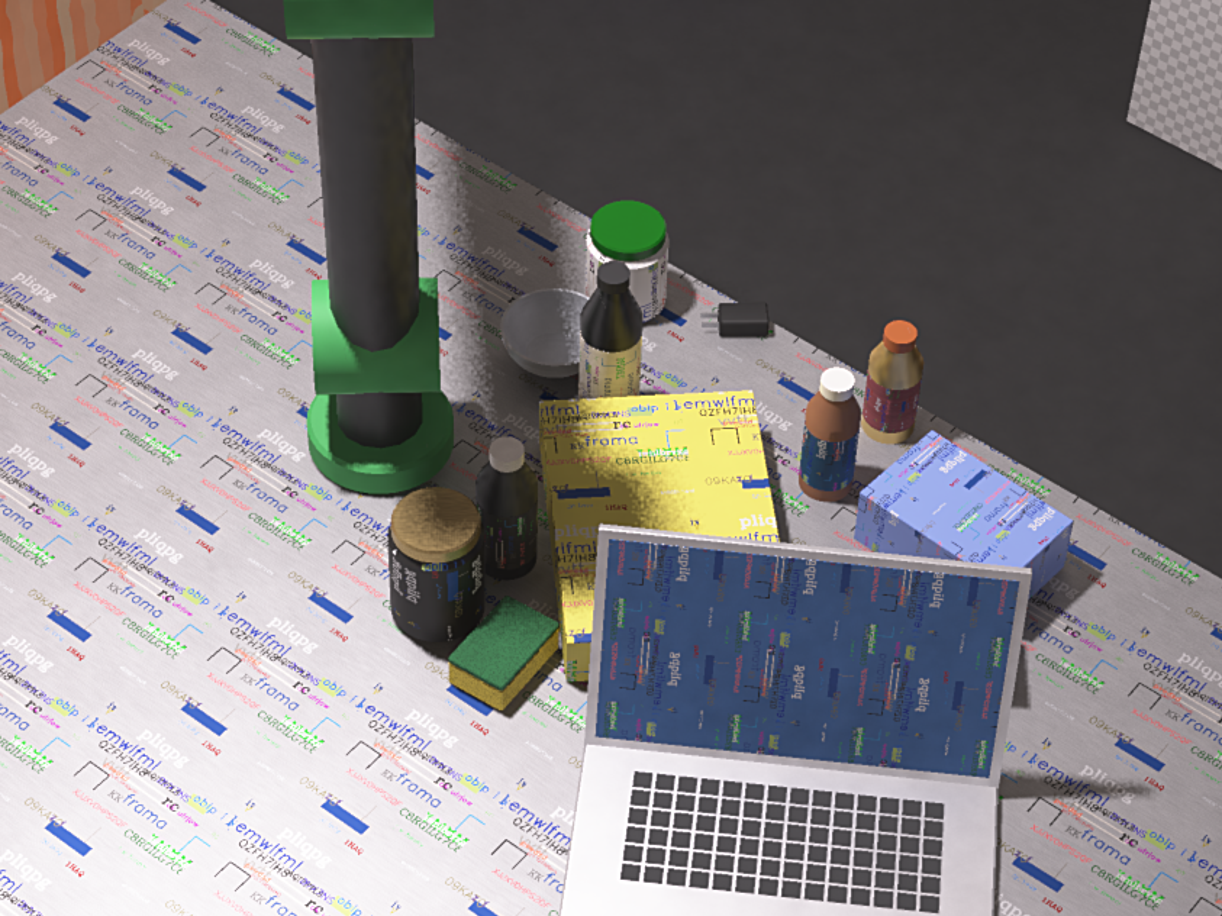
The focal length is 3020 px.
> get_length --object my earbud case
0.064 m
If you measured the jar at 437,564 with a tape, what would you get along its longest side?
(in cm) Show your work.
Depth ≈ 262.2 cm
Edge pixels: (434, 487), (438, 641)
Size in the image = √((438 - 434)² + (641 - 487)²) = 154 px
Real size = depth · size in the image / focal length = 262.2 · 154 / 3020 = 13.4 cm
